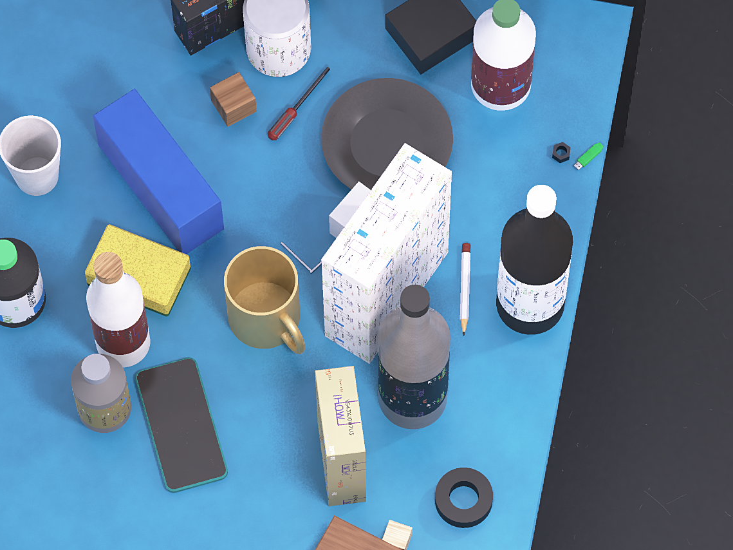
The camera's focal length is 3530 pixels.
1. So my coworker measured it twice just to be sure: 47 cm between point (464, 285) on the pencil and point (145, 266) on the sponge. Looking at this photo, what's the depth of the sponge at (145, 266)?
approx. 516 cm
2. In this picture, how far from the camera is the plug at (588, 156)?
approx. 527 cm
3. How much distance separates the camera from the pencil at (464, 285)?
approx. 519 cm
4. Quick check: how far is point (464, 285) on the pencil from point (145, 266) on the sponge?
47 cm
